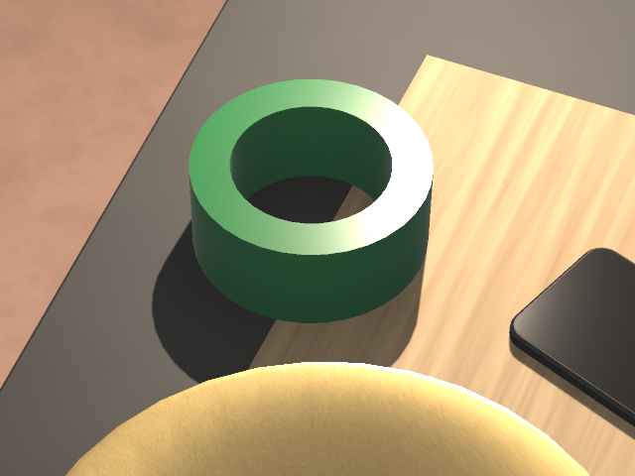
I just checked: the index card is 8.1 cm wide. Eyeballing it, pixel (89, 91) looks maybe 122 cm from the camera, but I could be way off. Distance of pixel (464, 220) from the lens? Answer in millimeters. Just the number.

1019

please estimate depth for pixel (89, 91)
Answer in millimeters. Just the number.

2068

